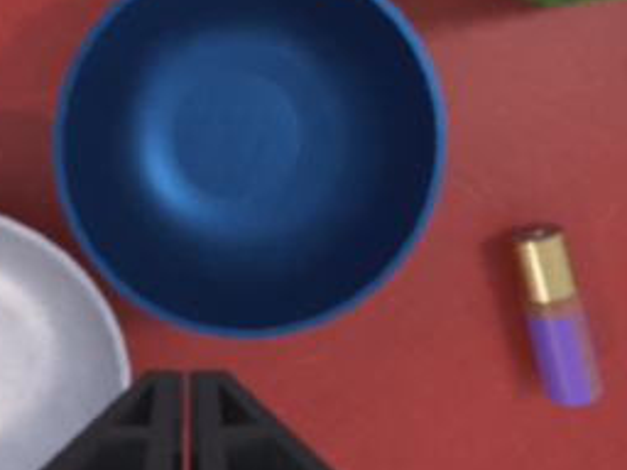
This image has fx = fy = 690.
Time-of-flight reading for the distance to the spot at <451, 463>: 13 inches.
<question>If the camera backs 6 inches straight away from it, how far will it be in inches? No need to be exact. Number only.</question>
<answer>19</answer>
